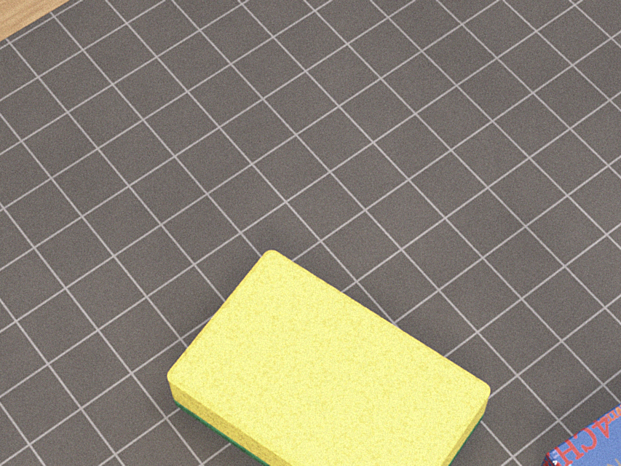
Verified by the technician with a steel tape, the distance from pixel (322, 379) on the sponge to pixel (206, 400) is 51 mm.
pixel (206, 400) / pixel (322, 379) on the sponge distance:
51 mm.
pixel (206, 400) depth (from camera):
587 mm.
